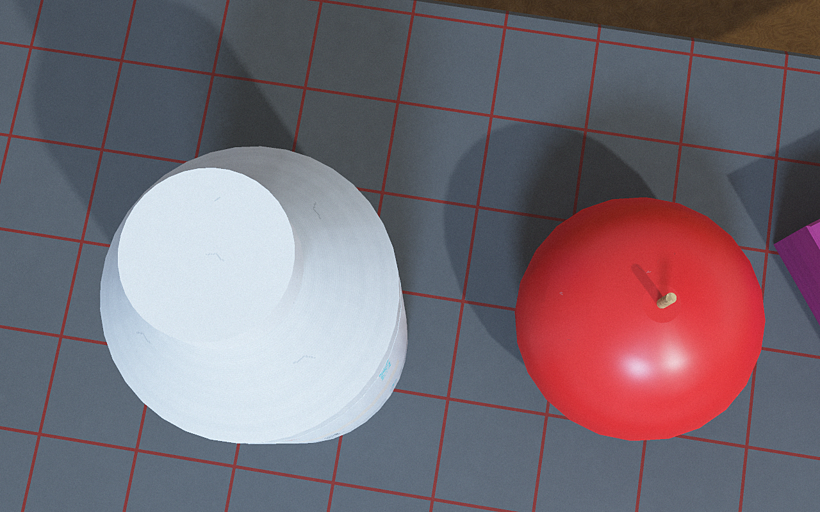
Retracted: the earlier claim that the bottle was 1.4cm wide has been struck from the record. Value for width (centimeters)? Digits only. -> 6.2
